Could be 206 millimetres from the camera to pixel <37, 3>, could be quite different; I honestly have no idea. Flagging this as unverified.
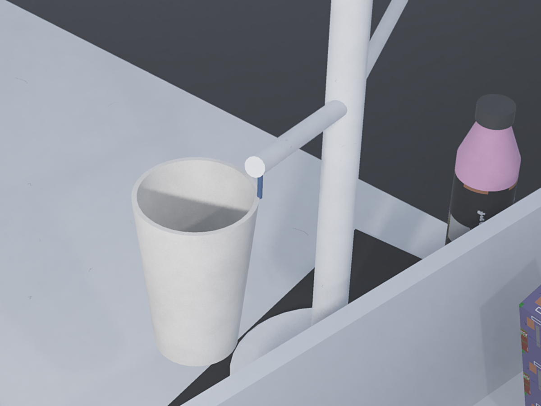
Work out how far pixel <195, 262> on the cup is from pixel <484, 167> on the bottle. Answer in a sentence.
Between pixel <195, 262> on the cup and pixel <484, 167> on the bottle, the distance is 370 millimetres.
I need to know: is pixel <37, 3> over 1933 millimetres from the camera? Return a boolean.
true
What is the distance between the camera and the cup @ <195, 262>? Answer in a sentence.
The distance from the camera to the cup @ <195, 262> is 836 millimetres.
